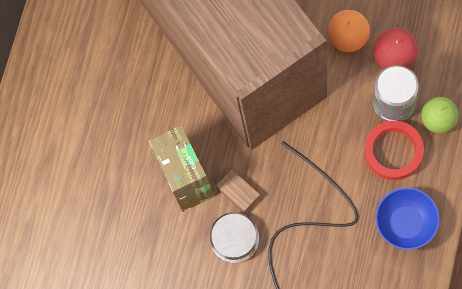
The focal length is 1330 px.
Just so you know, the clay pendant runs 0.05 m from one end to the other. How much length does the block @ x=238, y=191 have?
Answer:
about 0.07 m
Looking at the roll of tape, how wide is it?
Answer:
about 0.1 m
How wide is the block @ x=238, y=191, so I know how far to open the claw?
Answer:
about 0.04 m
